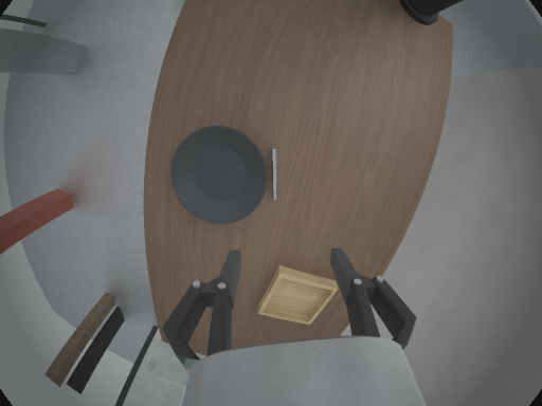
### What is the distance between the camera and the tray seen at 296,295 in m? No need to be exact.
Close to 0.41 meters.

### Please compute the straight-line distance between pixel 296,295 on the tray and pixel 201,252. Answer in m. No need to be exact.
Roughly 0.22 meters.

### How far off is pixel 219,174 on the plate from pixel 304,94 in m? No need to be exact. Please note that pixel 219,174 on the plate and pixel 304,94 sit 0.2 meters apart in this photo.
Straight line: 0.2 meters.

